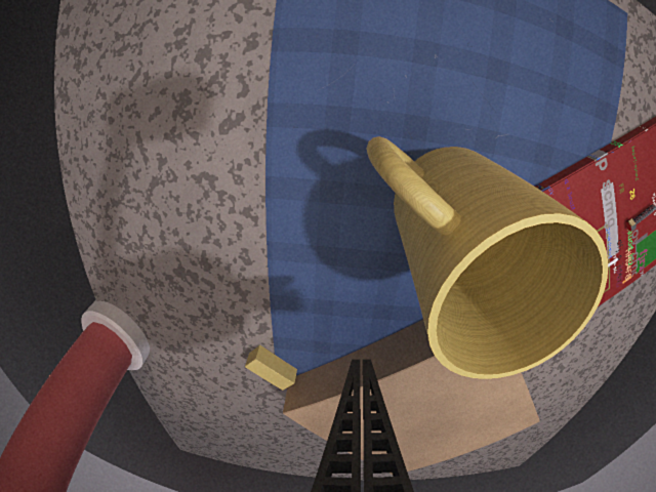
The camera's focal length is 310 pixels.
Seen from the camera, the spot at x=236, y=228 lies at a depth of 21.4 cm.
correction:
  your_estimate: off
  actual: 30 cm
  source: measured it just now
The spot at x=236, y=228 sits 30 cm from the camera.
